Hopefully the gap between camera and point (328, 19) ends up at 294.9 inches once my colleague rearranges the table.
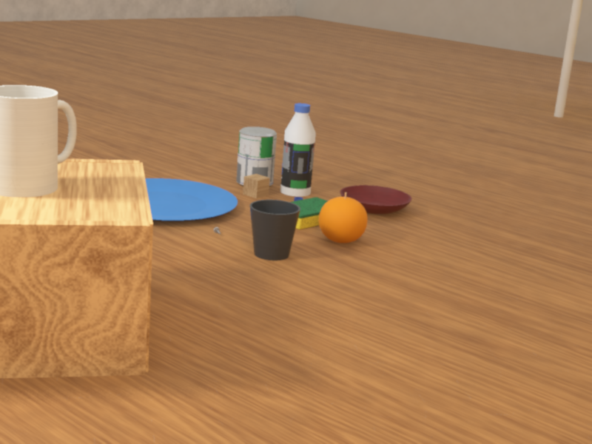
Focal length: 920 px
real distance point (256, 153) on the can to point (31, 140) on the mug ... 31 inches
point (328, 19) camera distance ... 213.3 inches
